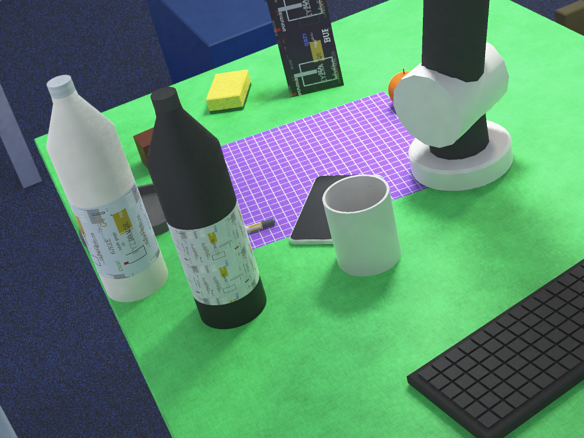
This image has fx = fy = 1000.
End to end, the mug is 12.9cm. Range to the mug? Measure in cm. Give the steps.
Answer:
Real size ≈ 12.9 cm (from the question)
Opposite edges: (352, 176), (372, 275)
Apparent size = √((372 - 352)² + (275 - 176)²) = 101 px
Depth = focal length × real size / apparent size = 1000 × 12.9 / 101 = 127.7 cm
